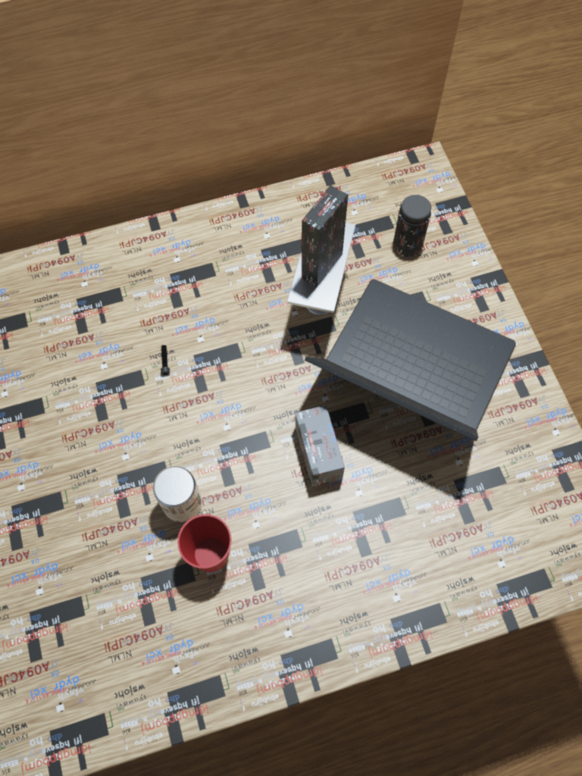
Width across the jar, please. 0.06 m
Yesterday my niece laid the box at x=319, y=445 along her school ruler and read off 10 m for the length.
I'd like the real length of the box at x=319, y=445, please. Roughly 0.14 m. The 10 m figure must have the wrong number or unit.
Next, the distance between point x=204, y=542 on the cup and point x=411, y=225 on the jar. 0.73 m
